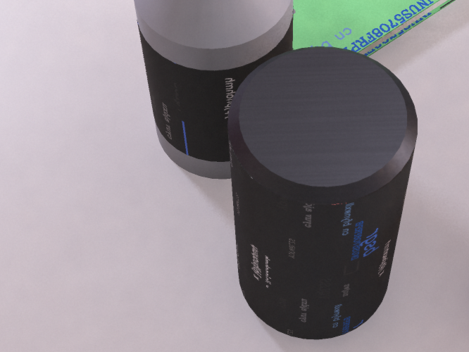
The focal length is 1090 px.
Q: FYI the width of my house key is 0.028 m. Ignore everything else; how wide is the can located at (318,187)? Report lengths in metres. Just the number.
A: 0.062
